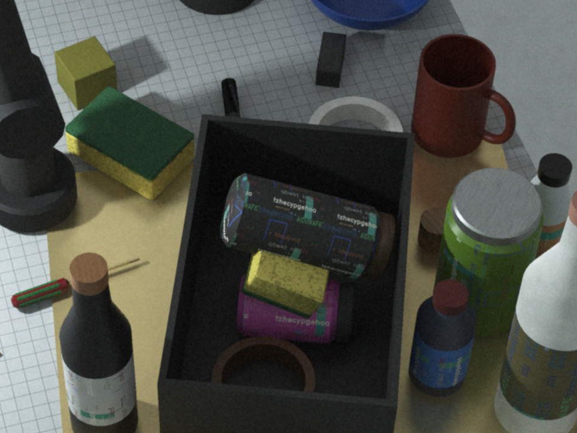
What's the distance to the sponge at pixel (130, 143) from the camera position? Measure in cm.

approx. 170 cm

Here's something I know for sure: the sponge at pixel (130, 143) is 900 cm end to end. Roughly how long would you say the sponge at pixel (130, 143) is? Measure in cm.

I think there's been a mix-up: it looks like 12 cm, not 900 cm.

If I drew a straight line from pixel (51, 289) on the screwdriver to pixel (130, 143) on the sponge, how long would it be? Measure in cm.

approx. 18 cm

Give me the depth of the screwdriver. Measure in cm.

approx. 161 cm

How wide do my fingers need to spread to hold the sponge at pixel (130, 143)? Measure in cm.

approx. 8 cm

